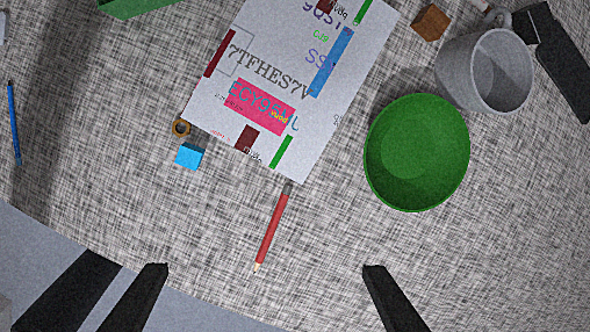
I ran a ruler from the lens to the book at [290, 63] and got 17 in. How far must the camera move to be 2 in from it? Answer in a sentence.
That comes to 15 in.
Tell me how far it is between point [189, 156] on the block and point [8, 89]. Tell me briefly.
Straight line: 12.2 in.
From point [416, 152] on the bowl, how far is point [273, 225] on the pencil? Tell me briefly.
8.8 in
